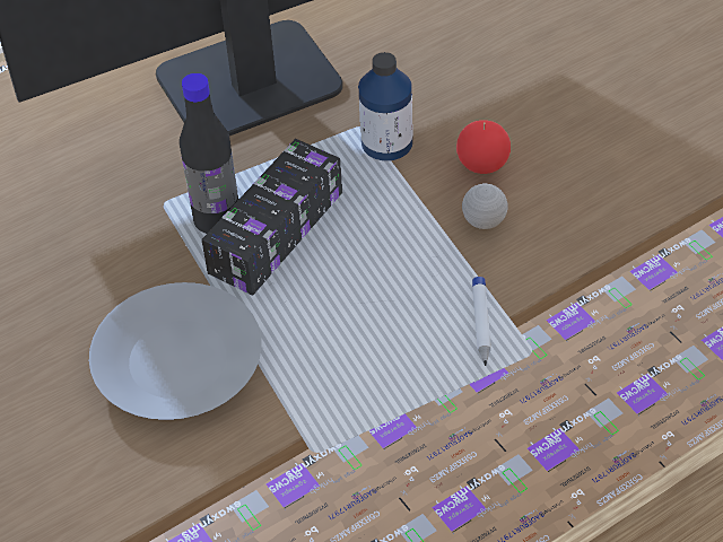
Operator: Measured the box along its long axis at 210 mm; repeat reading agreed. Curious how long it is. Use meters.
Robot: 0.21 m
